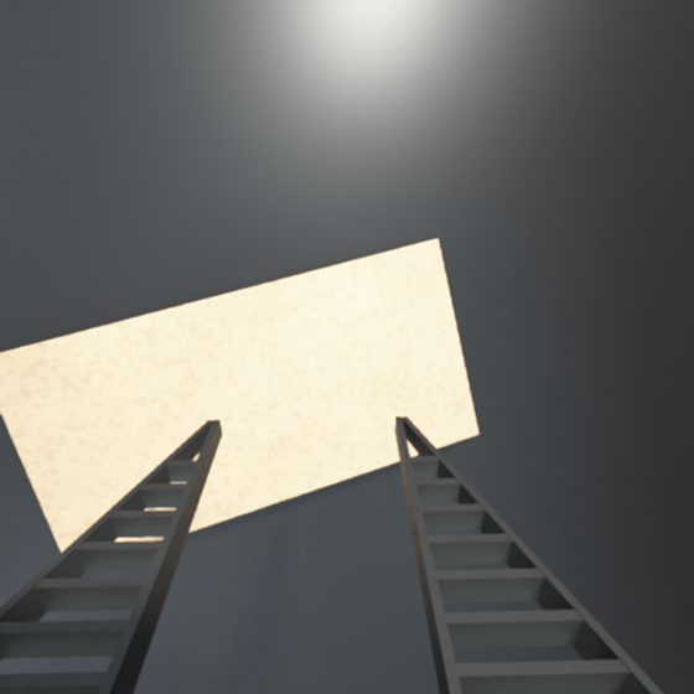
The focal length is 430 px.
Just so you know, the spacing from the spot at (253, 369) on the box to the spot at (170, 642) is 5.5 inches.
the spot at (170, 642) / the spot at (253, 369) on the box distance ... 5.5 inches
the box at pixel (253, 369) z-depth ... 6.7 inches
